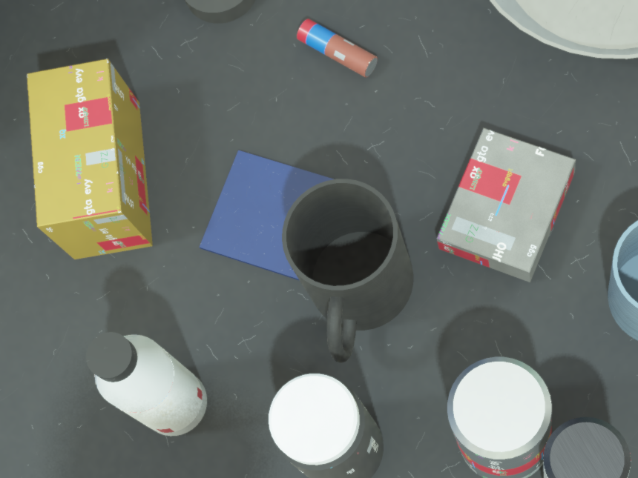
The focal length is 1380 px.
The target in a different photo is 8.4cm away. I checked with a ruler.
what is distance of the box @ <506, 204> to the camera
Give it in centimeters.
approximately 101 cm

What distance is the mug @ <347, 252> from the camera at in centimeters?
approximately 104.1 cm

